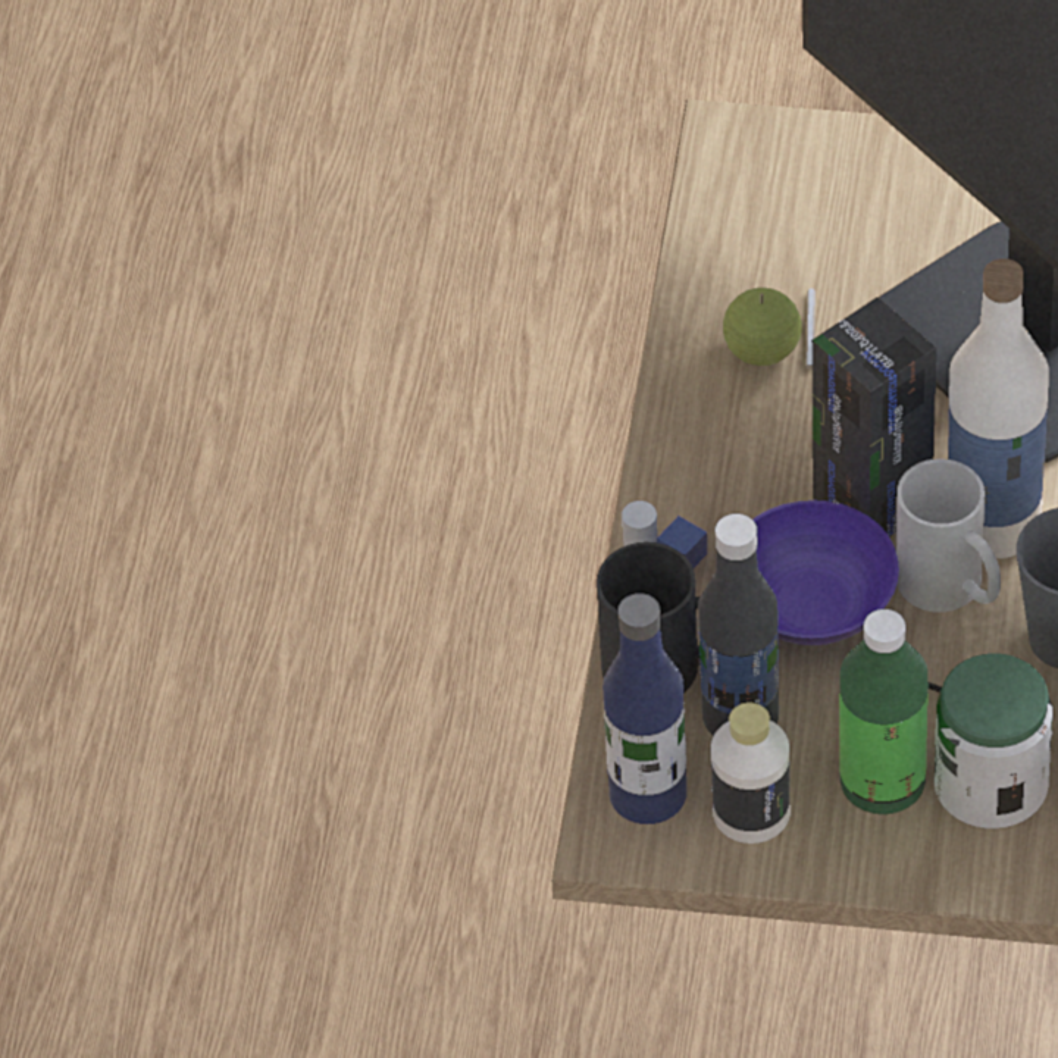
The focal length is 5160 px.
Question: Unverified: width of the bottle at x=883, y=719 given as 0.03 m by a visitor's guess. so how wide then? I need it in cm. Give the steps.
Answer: Distance from the camera ≈ 385.6 cm
Endpoints: (841, 711), (926, 711)
Size in the image = 926 - 841 = 85 px
Real size = distance from the camera * size in the image / focal length = 385.6 * 85 / 5160 = 6.4 cm
